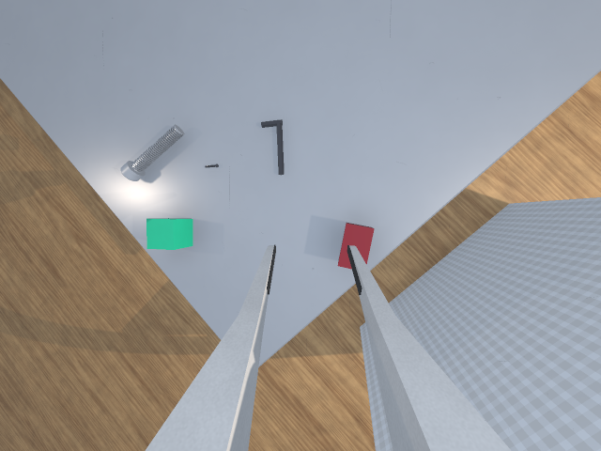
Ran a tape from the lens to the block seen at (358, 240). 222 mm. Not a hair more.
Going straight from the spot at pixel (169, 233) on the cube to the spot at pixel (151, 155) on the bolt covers 96 mm.
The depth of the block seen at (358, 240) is 222 mm.
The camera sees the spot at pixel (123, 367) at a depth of 956 mm.
